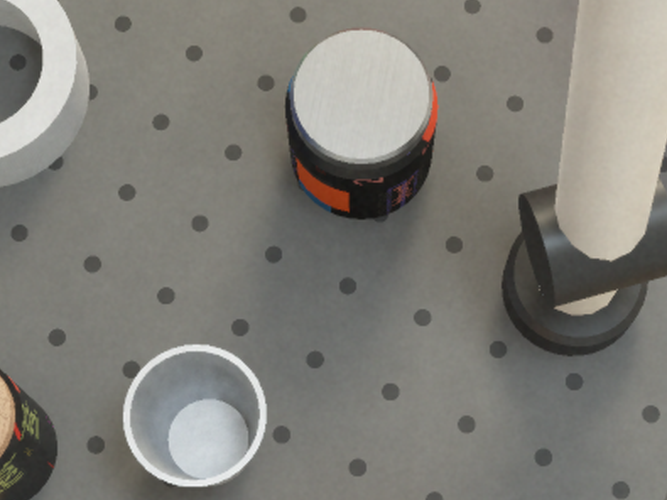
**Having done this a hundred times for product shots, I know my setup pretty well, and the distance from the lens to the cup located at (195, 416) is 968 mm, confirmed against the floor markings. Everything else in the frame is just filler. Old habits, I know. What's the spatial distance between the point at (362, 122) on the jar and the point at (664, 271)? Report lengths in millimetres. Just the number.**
162

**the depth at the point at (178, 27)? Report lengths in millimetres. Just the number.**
1023

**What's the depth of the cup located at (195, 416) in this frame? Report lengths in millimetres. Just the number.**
968

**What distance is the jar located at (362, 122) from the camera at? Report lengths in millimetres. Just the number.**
902

